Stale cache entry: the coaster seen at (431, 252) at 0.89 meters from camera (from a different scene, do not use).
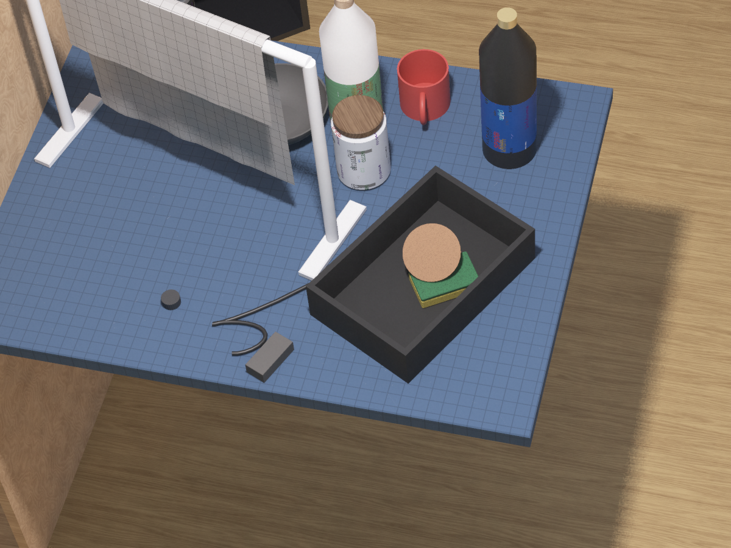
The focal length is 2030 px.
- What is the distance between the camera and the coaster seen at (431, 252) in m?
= 3.1
